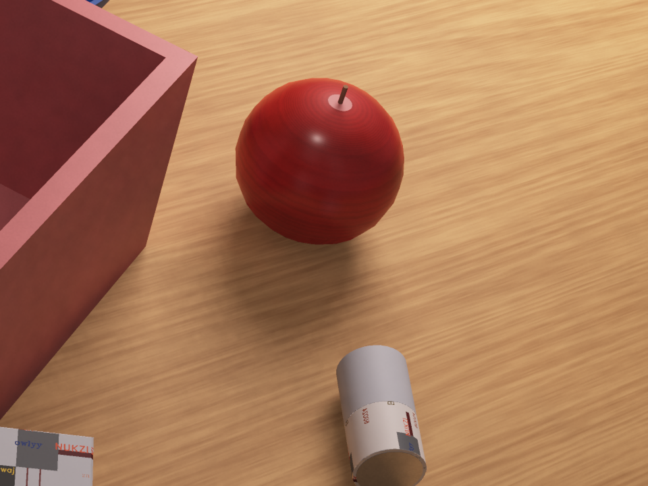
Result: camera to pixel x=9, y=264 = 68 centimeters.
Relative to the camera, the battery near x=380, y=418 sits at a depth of 79 centimeters.
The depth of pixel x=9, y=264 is 68 centimeters.
